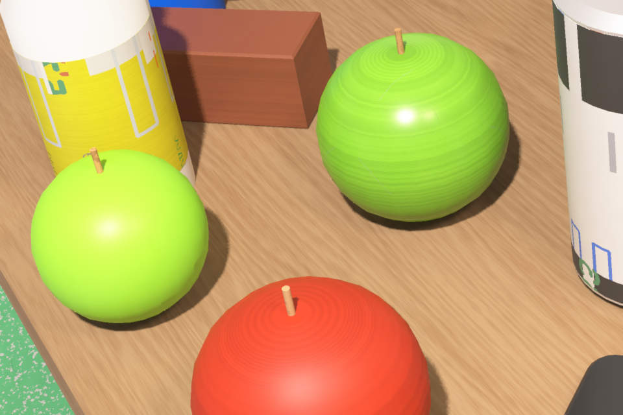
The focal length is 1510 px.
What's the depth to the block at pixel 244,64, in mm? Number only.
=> 643
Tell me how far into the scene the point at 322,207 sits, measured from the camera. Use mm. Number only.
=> 611
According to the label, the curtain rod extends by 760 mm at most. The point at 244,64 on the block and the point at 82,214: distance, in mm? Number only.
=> 134
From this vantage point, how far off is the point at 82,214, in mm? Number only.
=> 538
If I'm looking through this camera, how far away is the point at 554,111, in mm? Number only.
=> 636
